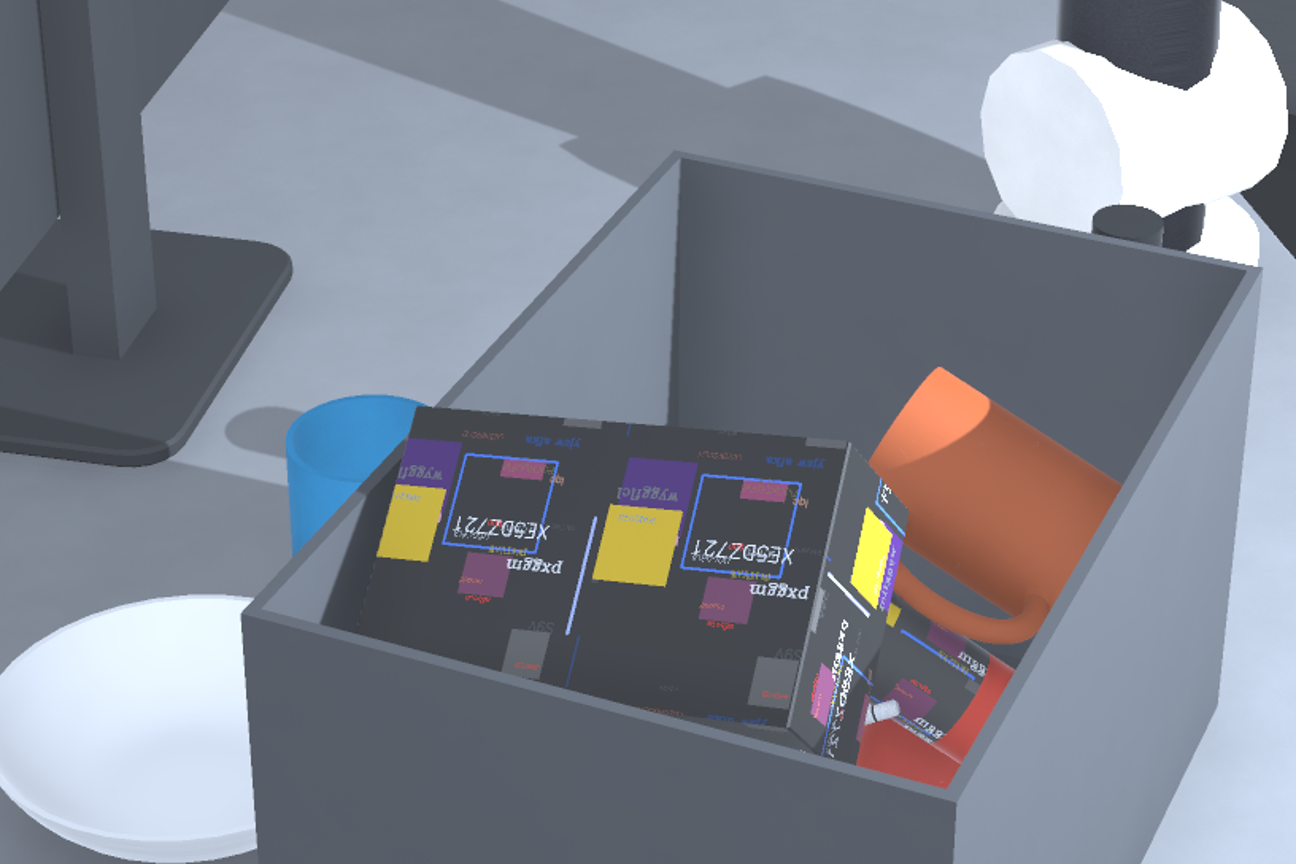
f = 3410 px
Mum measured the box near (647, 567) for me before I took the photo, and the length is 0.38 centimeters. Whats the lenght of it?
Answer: That 0.38 centimeters doesn't fit this picture. I'd estimate 18 centimeters.
